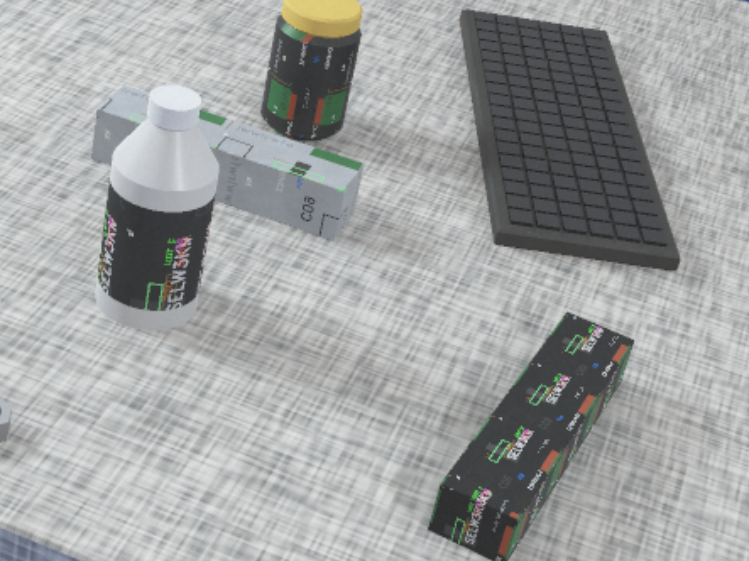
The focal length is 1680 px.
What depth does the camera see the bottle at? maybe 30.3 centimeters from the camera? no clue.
97.8 centimeters.
